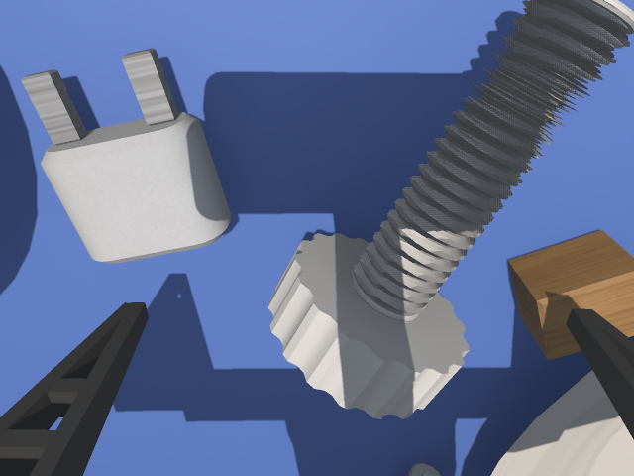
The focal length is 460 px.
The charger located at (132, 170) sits 9.9 centimeters from the camera.
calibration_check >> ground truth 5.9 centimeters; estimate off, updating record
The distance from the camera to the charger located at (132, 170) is 5.9 centimeters.
